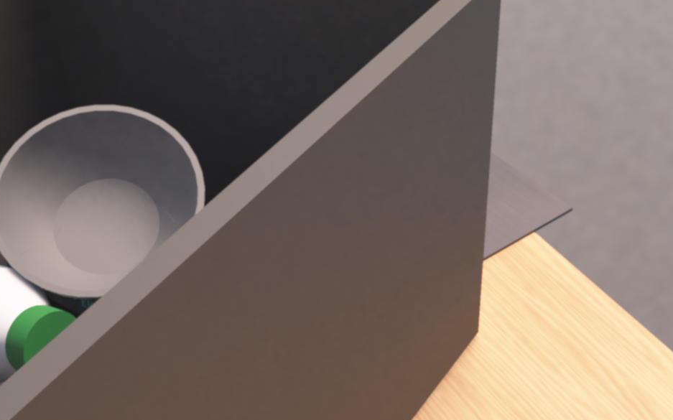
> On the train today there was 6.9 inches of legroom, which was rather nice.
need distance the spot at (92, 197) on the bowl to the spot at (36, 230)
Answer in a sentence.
Taking depth into account, the spot at (92, 197) on the bowl and the spot at (36, 230) are 1.2 inches apart.
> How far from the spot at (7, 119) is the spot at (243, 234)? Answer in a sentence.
The spot at (243, 234) and the spot at (7, 119) are 13.4 inches apart.
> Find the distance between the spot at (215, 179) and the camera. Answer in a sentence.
Measured from the camera, the spot at (215, 179) is 24.5 inches away.
